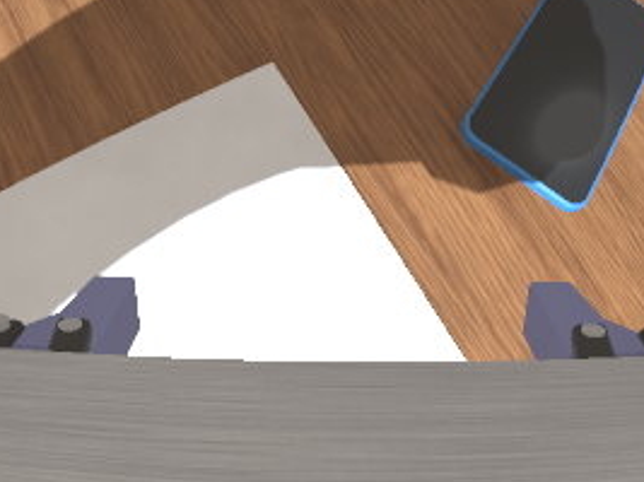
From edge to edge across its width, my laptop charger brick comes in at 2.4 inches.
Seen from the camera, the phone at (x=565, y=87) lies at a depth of 14.1 inches.
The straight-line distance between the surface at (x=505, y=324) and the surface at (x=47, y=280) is 7.9 inches.
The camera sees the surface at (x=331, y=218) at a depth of 12.7 inches.
